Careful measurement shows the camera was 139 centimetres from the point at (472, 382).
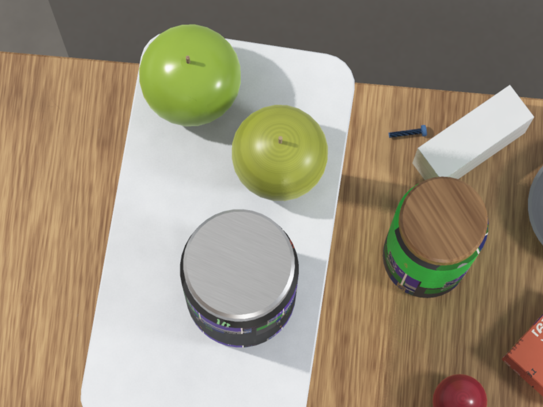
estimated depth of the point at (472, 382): 139 centimetres
